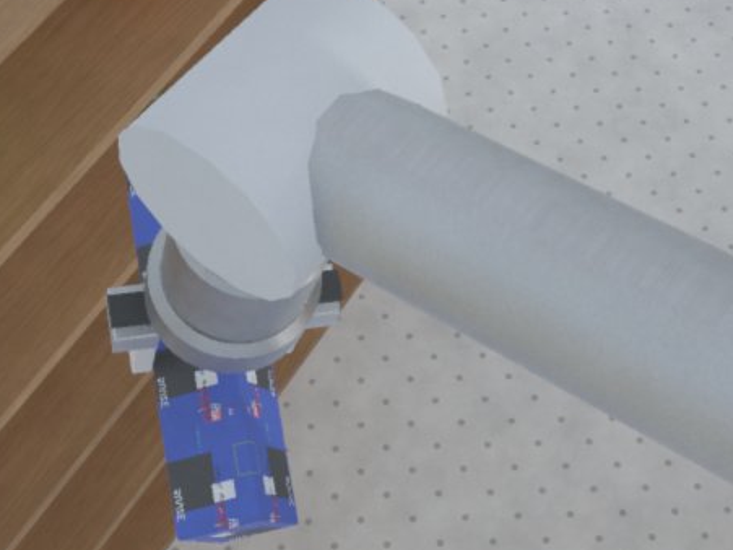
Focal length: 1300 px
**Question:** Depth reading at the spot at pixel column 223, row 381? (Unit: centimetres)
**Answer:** Measured from the camera, the spot at pixel column 223, row 381 is 60.6 cm away.

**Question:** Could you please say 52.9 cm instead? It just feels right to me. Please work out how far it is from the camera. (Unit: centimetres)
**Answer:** The spot at pixel column 223, row 381 sits 60.6 cm from the camera.

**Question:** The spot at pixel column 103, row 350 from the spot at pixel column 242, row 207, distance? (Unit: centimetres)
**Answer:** The 3D distance between the spot at pixel column 103, row 350 and the spot at pixel column 242, row 207 comes to 89.3 cm.

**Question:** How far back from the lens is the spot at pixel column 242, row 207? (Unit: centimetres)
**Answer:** Measured from the camera, the spot at pixel column 242, row 207 is 37.7 cm away.

